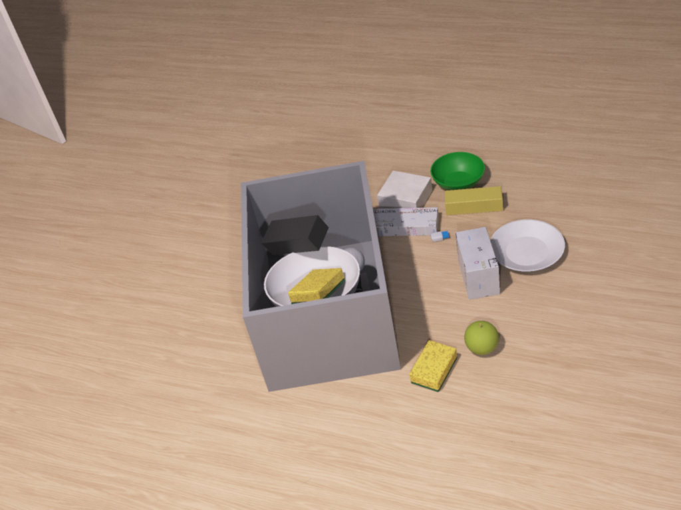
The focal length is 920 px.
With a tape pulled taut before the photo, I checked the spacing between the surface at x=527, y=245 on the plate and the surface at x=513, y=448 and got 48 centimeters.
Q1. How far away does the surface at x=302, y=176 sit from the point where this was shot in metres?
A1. Around 1.79 m

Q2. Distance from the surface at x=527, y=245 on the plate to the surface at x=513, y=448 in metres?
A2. 0.48 m

